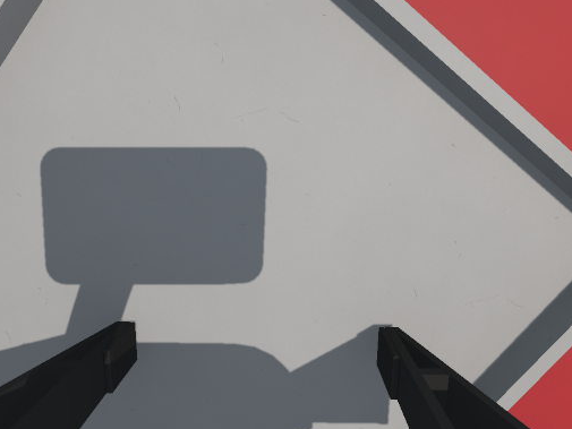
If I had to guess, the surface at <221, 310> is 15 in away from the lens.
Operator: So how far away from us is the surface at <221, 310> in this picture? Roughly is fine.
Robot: 4 in
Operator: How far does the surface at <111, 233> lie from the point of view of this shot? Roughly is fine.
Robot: 4 in
